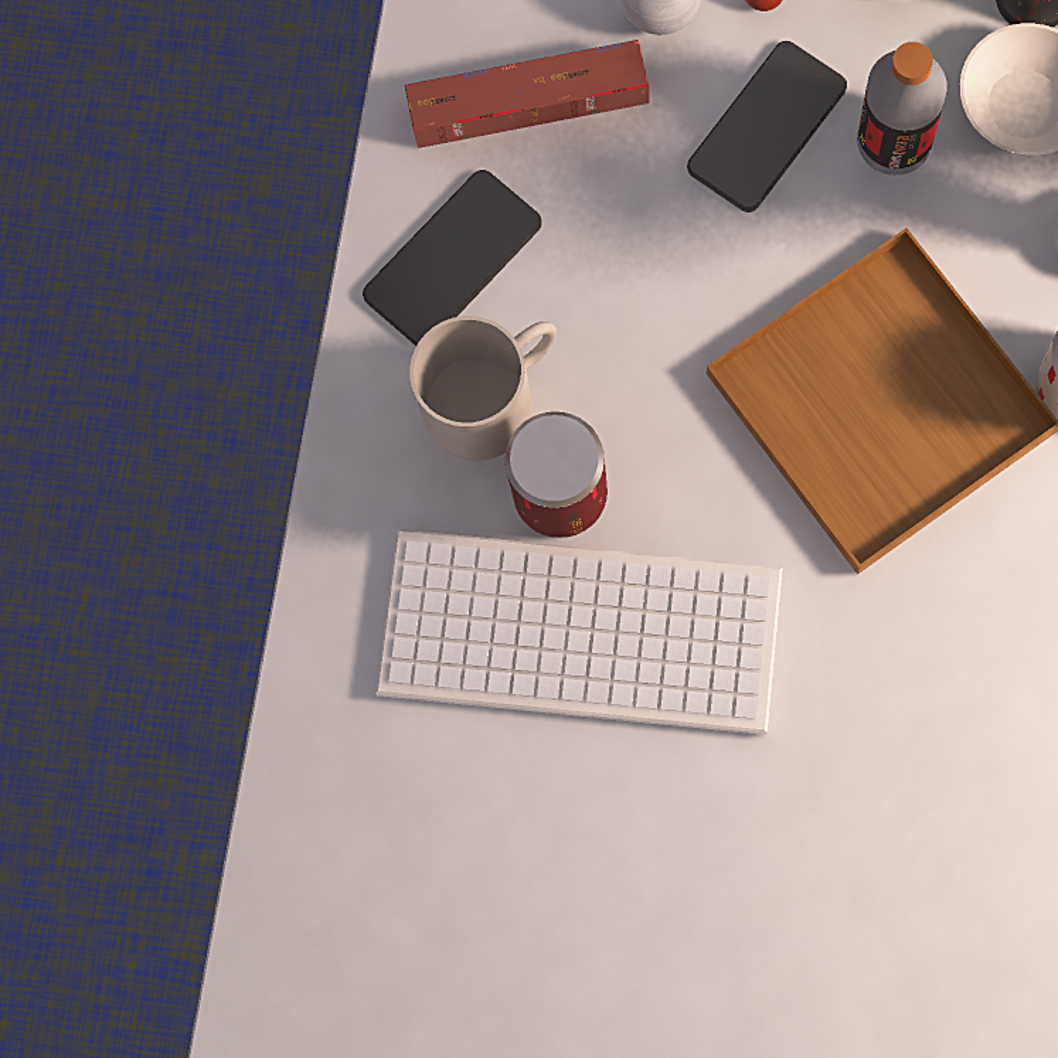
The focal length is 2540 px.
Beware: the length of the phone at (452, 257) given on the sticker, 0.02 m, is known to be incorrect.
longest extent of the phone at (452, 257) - 0.15 m
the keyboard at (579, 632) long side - 0.3 m
